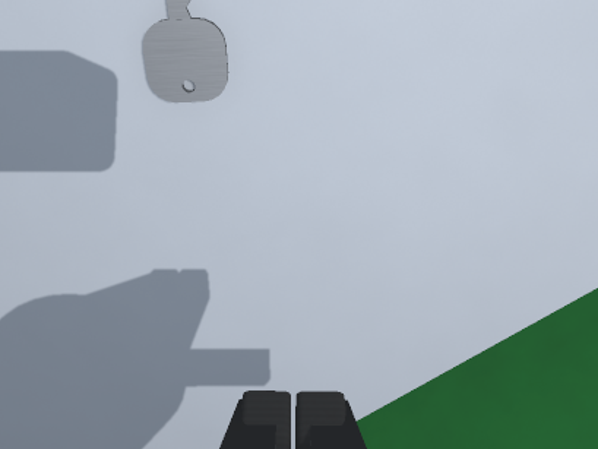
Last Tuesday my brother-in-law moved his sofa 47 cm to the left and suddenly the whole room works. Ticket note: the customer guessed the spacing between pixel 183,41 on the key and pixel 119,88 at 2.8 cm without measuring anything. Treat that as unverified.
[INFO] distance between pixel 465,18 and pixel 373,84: 3.3 cm
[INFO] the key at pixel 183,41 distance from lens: 15.6 cm
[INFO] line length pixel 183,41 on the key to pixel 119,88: 2.7 cm
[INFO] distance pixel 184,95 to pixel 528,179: 12 cm
